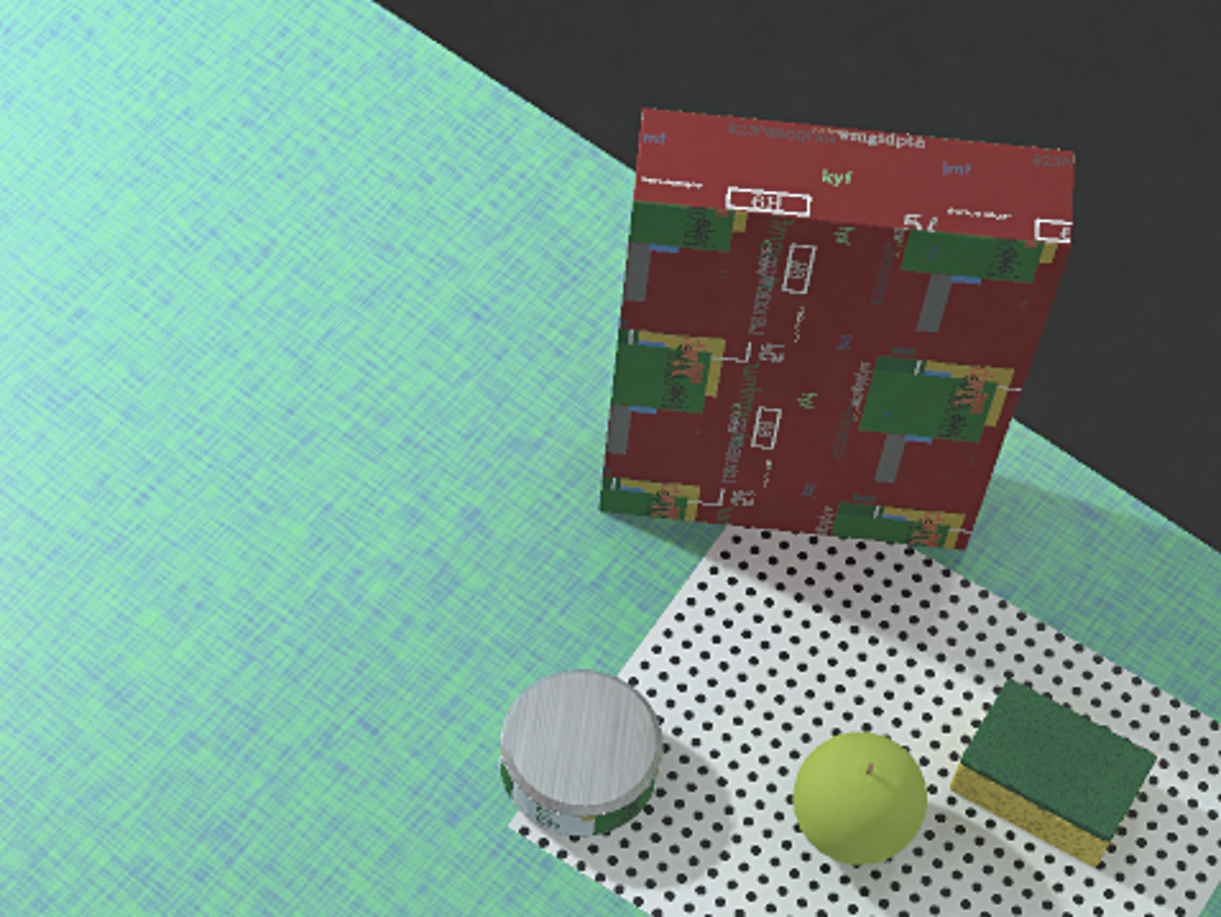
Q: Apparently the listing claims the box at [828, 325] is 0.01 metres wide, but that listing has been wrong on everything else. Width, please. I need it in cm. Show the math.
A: Depth ≈ 141.1 cm
Opposite edges: (623, 308), (1034, 352)
Apparent span = √((1034 - 623)² + (352 - 308)²) = 413 px
Focal length ≈ 2860 px
Real span = depth × apparent span / focal length = 141.1 × 413 / 2860 = 20.4 cm
